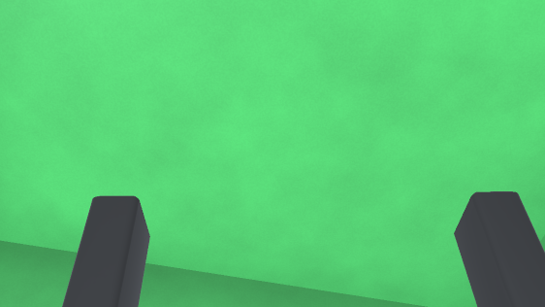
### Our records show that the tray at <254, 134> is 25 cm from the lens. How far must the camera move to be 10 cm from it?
It works out to 15 cm.

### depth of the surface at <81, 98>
Depth: 23.7 cm.

